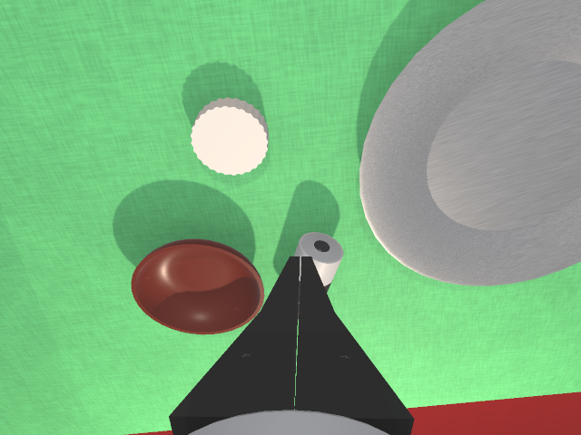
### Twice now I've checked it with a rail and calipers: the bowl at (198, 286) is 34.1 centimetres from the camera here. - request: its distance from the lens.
34.1 centimetres.

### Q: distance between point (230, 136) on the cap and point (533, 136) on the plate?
19.1 centimetres.

